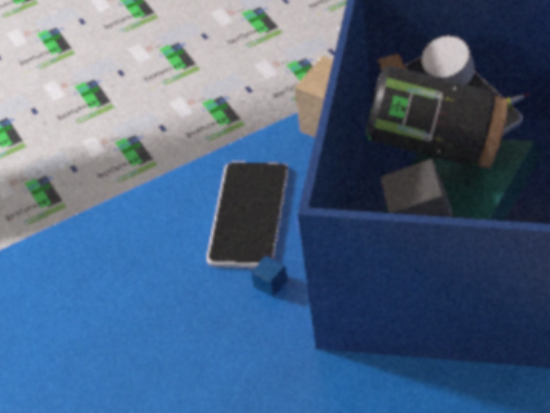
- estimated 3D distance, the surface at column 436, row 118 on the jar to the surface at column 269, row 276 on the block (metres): 0.3
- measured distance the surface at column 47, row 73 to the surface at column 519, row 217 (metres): 1.7
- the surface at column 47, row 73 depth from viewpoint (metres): 3.5
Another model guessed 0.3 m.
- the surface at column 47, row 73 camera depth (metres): 3.5
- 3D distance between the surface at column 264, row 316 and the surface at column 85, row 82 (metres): 1.6
